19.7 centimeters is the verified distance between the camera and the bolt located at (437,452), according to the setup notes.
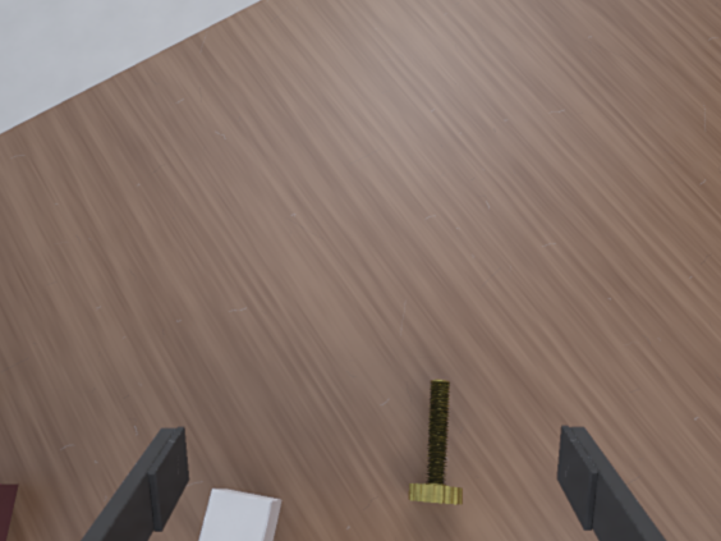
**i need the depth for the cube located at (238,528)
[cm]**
Depth: 18.3 centimetres.

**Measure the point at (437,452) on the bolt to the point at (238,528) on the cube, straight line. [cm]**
It comes to 6.9 centimetres.

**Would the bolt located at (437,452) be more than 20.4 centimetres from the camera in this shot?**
No.

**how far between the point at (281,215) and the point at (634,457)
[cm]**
It comes to 16.4 centimetres.

